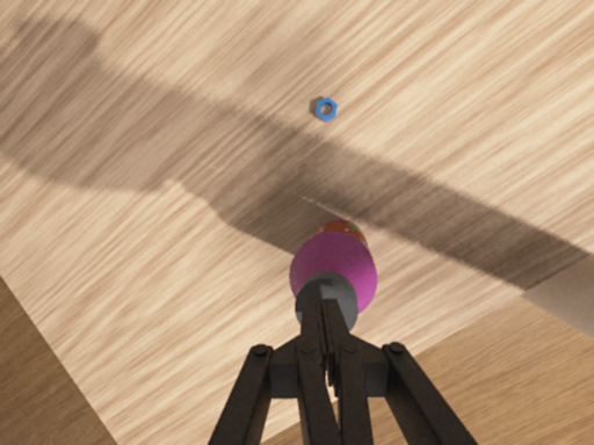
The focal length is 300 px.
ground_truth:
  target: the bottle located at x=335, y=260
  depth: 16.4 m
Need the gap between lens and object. That 16.4 m doesn't fit this picture. I'd estimate 16.4 cm.
